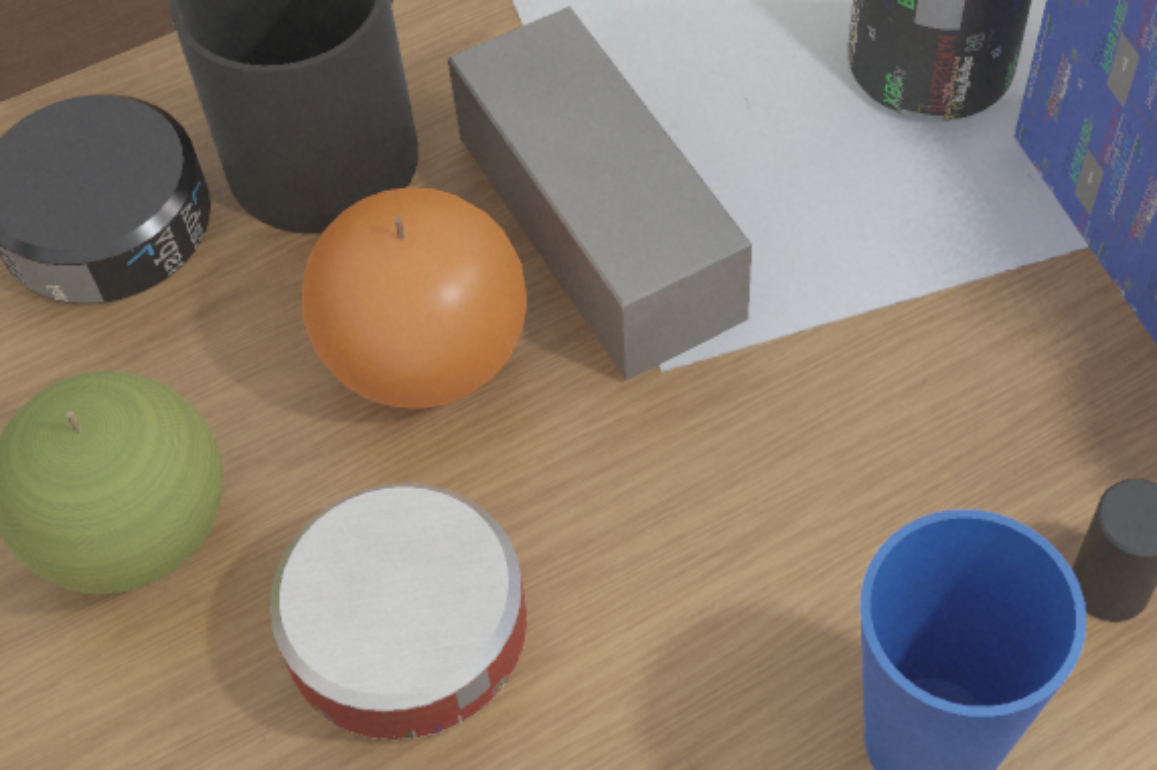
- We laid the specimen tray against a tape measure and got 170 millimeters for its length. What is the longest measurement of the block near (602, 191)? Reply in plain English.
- I make the block near (602, 191) about 148 millimeters.
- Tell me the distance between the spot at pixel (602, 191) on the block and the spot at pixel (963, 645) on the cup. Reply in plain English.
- Close to 216 millimeters.
